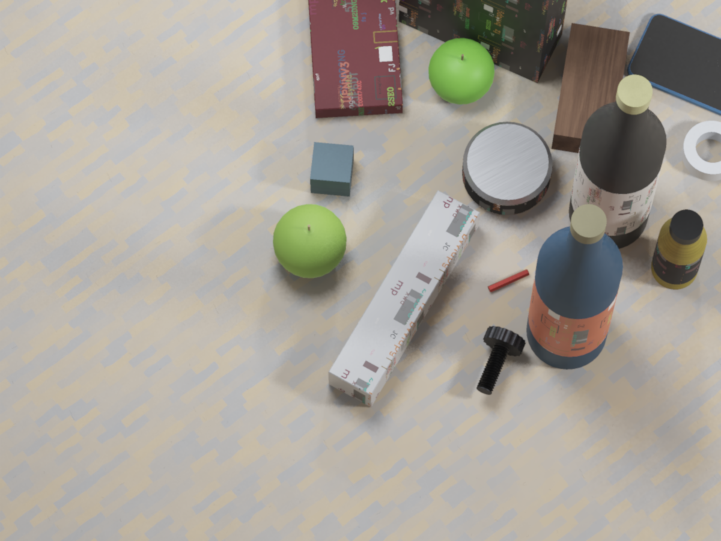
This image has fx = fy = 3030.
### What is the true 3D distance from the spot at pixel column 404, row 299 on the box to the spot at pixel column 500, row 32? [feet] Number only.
0.9

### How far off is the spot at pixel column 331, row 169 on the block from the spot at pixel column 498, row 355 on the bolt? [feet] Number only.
0.8

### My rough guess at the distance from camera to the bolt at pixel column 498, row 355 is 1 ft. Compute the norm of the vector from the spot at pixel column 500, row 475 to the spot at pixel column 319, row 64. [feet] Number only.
1.4

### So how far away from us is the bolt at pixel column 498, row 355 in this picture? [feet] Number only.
9.2

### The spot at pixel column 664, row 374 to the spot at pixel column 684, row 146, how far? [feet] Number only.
0.7

